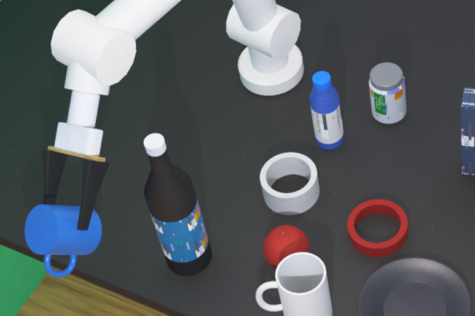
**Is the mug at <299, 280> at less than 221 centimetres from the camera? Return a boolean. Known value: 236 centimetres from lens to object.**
False

